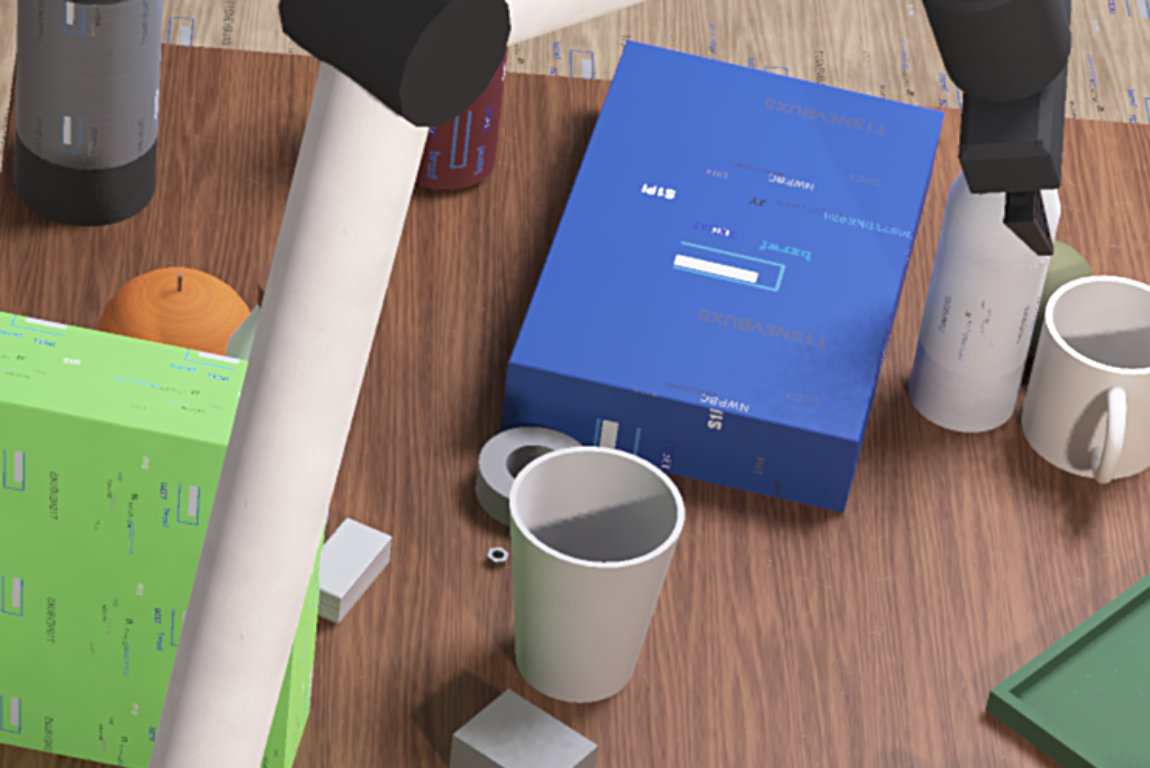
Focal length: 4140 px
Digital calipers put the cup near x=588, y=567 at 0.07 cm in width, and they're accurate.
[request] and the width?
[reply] I think there's been a mix-up: it looks like 0.07 m, not 0.07 cm.
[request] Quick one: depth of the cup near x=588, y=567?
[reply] Maybe 1.99 m.
